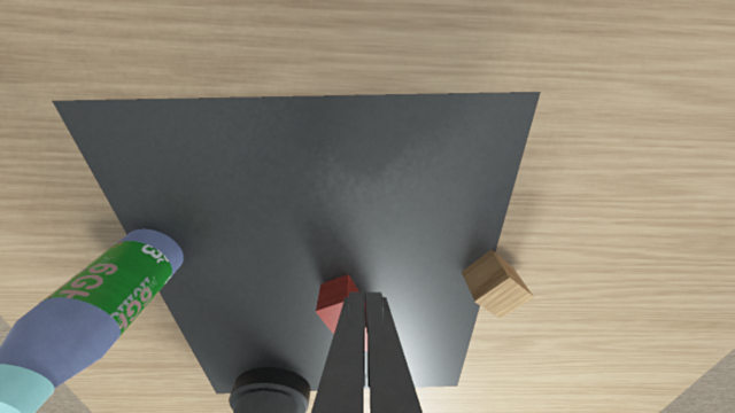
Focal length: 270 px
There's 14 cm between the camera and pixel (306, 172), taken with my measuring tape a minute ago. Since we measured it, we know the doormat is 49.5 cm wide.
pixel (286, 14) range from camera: 10.7 cm
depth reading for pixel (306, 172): 14 cm
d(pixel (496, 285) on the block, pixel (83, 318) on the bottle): 19.3 cm
